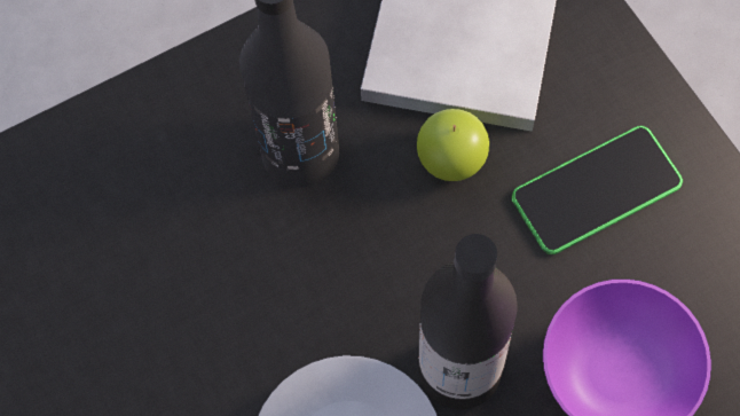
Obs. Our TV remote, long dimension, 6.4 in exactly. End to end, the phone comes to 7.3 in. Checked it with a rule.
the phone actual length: 7.3 in.
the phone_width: 3.5 in.
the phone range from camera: 59.8 in.
